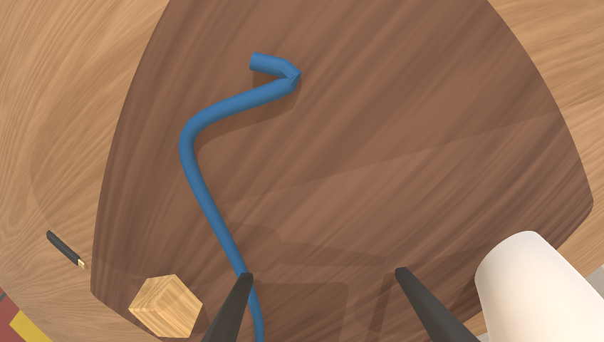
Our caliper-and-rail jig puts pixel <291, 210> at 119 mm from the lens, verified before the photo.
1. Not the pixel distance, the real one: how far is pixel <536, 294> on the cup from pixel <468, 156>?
72 mm.
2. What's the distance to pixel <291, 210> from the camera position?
119 mm.
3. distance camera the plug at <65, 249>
157 mm.
